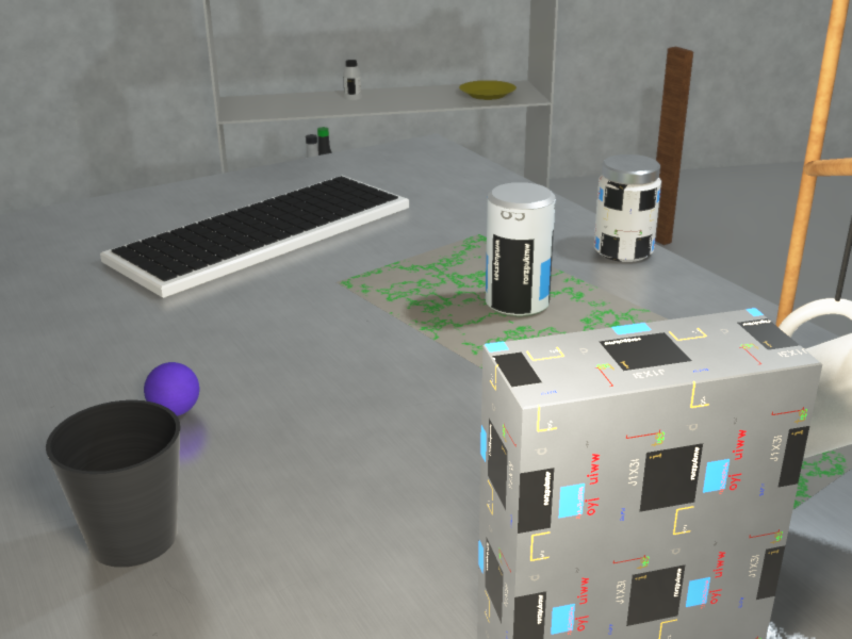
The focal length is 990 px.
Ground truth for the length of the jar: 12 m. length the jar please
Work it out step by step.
12 m can't be right, so I'll go by the picture.
Distance ≈ 110.0 cm
Edges: (622, 261), (632, 154)
Size in the image = sqrt((632 - 622)^2 + (261 - 154)^2) = 107 px
True size = distance * size in the image / focal length = 110.0 * 107 / 990 = 11.9 cm
